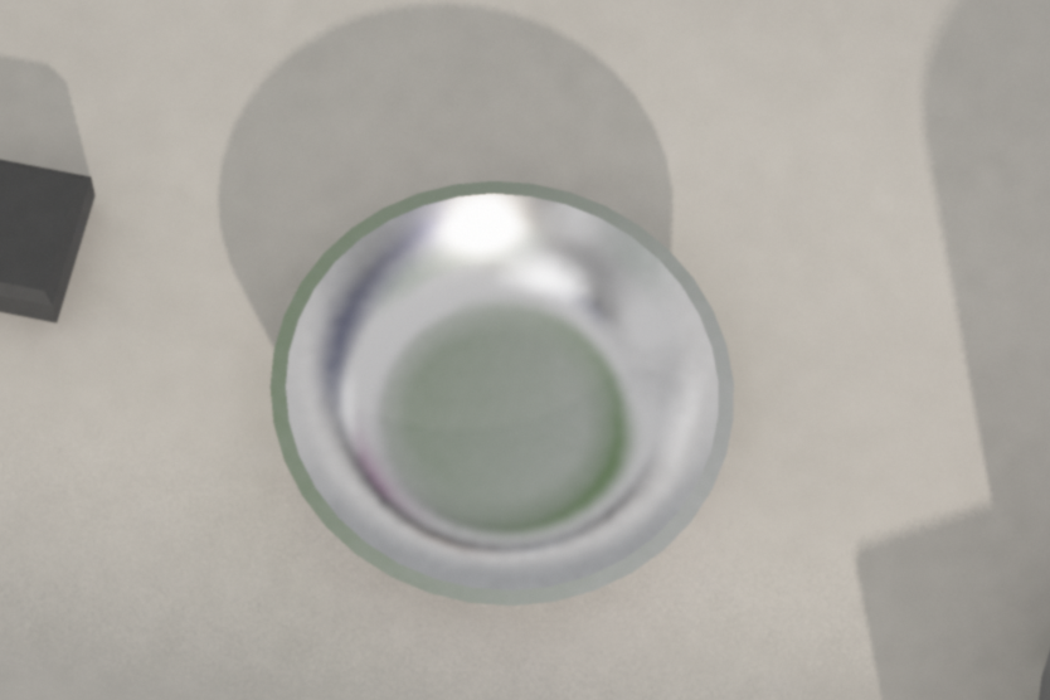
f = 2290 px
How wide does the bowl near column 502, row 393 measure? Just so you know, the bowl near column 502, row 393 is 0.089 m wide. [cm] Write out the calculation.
Actual size ≈ 8.9 cm (your figure)
So the width is 8.9 cm.
